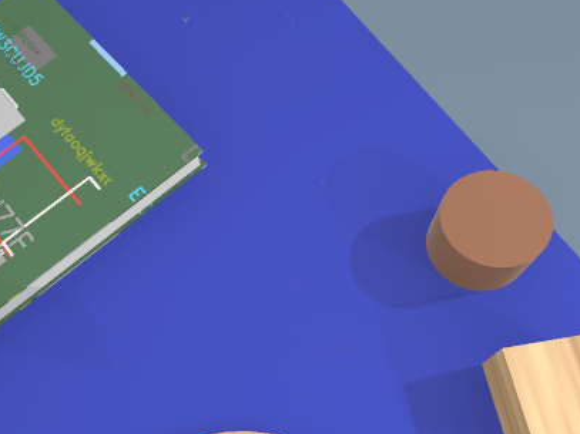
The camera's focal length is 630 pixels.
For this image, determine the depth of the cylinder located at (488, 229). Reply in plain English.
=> Depth: 8.3 in.
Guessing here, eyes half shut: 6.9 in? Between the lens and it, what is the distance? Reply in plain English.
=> 8.3 in.
